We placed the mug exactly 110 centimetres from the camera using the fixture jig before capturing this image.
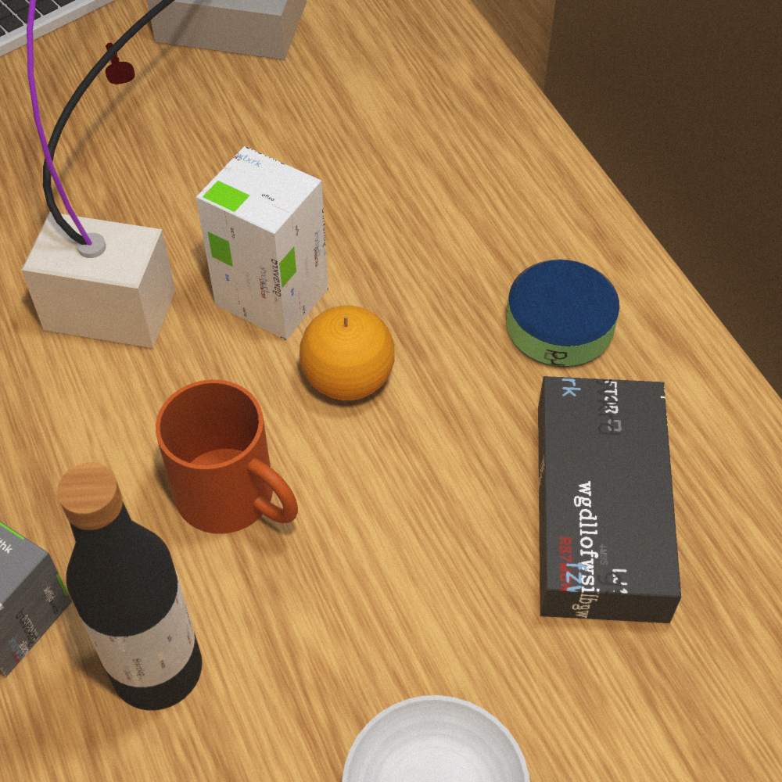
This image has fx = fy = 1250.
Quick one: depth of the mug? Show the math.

Depth ≈ 110.0 cm (given)
No estimate is needed, so the answer is 110.0 cm.
